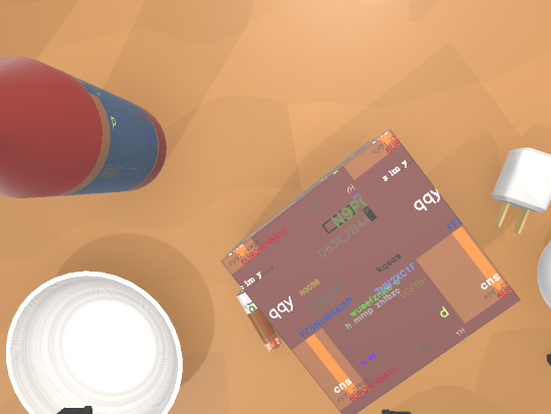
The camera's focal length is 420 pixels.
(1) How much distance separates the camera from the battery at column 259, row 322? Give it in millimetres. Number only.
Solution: 278
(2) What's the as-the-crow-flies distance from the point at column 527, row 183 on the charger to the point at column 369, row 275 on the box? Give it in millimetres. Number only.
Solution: 120
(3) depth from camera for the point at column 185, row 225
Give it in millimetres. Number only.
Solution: 288
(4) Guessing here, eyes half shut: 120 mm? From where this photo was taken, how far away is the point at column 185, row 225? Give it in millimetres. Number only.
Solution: 288
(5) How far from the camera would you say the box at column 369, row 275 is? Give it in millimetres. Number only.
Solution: 208
